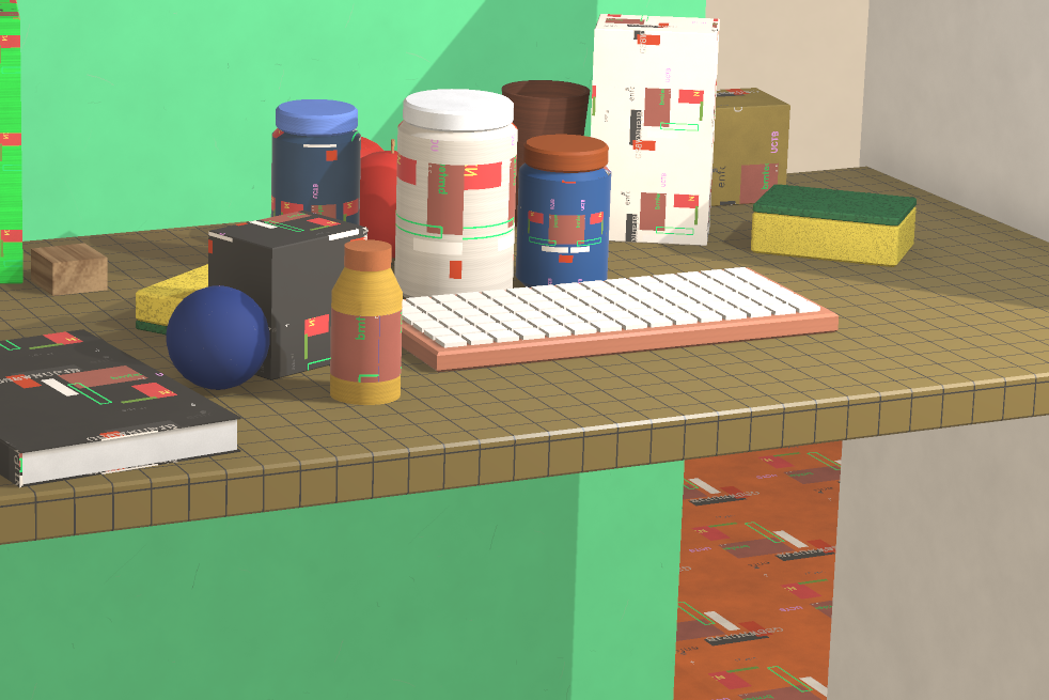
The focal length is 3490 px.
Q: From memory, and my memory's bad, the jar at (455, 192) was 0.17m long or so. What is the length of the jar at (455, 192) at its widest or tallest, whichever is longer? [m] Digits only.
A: 0.14
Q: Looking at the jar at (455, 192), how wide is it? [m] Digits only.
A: 0.08
